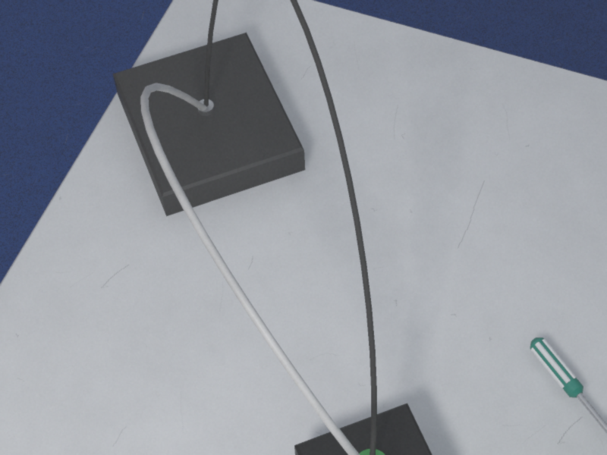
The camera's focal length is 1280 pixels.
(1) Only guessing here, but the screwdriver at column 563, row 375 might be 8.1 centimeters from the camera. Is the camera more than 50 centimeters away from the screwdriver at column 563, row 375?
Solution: yes
